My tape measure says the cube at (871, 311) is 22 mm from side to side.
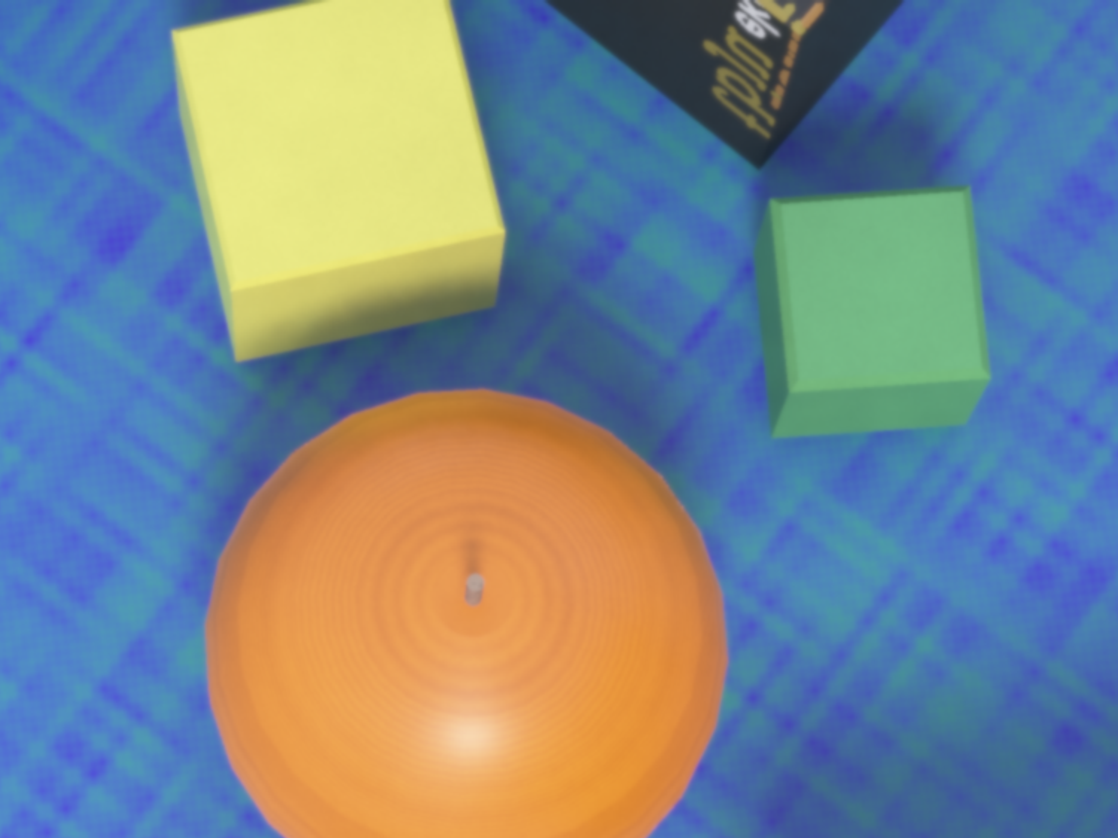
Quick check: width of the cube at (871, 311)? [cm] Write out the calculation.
True size = 2.2 cm, as given
Answer: 2.2 cm
